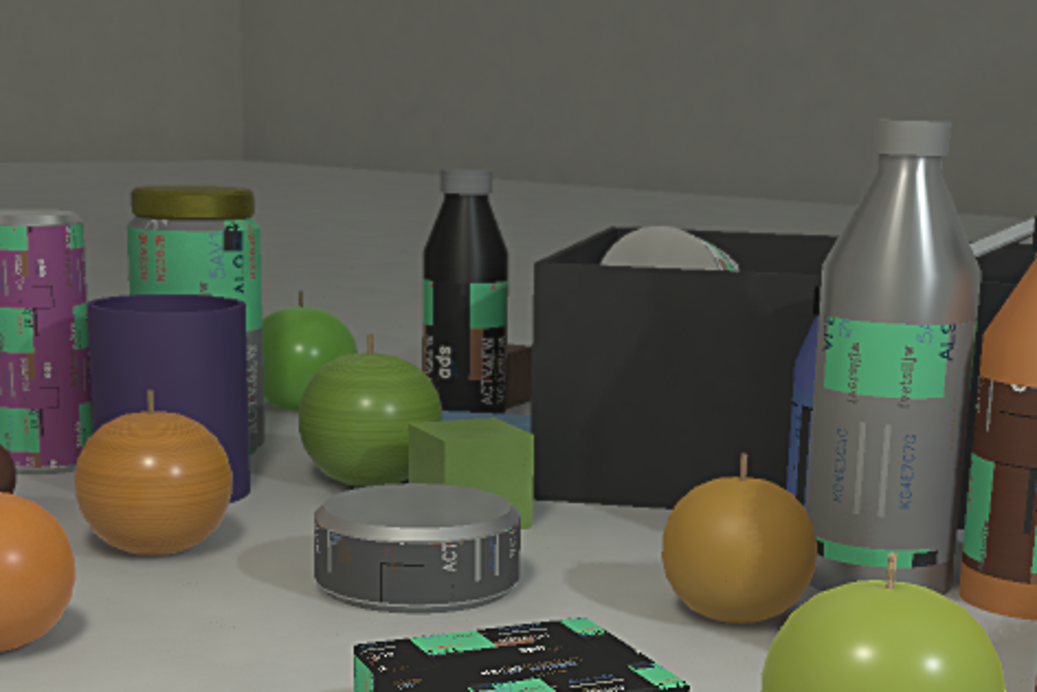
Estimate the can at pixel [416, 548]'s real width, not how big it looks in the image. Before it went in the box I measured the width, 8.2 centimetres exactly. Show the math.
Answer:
True size ≈ 8.2 cm, as given
No estimate is needed, so the answer is 8.2 cm.
